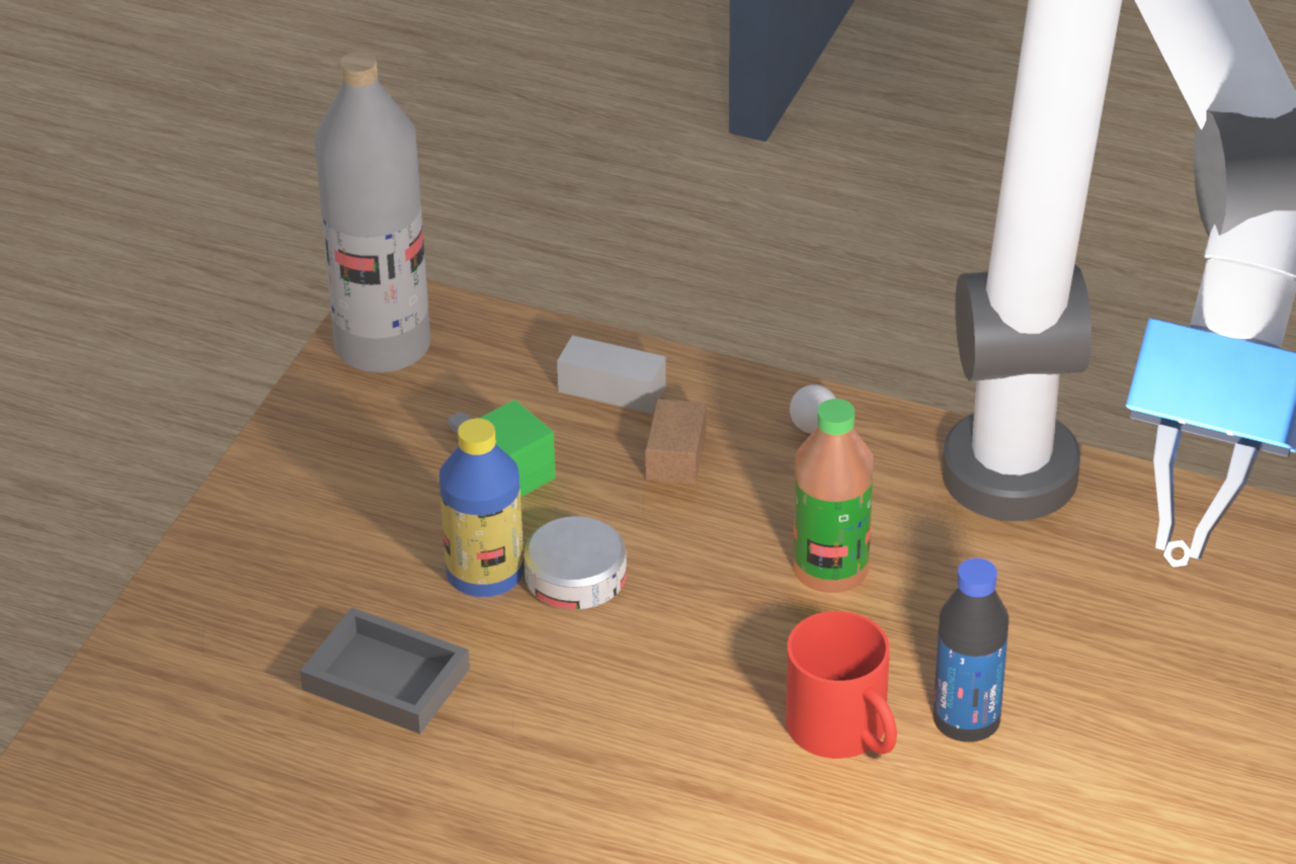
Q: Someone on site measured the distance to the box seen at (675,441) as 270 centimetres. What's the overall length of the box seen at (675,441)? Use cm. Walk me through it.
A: Distance = 270.0 cm (given)
Endpoints: (671, 482), (679, 401)
Apparent size = sqrt((679 - 671)^2 + (482 - 401)^2) = 81 px
Focal length: about 3360 px
Physical size = distance * apparent size / focal length = 270.0 * 81 / 3360 = 6.5 cm
